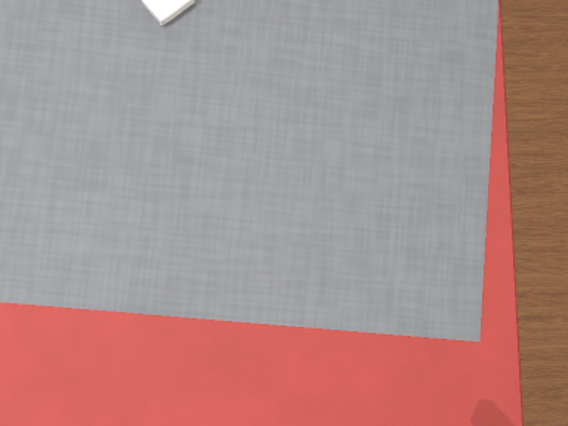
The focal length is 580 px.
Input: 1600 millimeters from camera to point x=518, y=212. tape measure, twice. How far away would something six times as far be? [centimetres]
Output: 960
